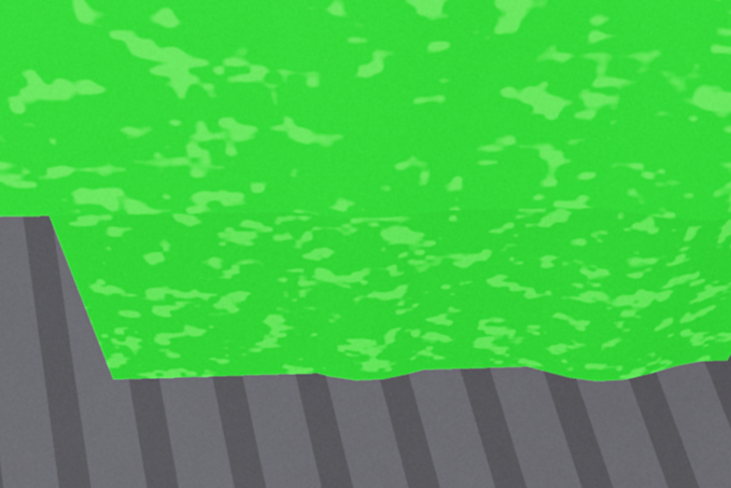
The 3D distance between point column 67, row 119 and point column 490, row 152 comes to 7.1 centimetres.
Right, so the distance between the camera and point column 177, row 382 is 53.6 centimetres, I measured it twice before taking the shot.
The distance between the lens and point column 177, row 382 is 53.6 centimetres.
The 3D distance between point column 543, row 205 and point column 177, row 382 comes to 31.5 centimetres.
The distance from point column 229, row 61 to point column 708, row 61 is 7.4 centimetres.
